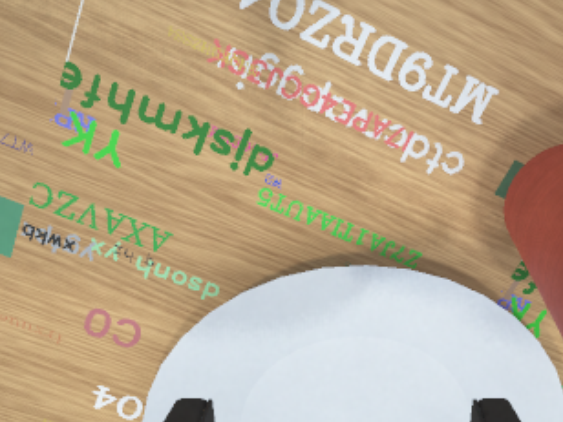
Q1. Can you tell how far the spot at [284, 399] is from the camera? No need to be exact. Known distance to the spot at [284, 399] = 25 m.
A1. It looks closer to 25 cm, so I'd double-check that 25 m.

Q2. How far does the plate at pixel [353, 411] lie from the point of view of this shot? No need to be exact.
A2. 25 cm

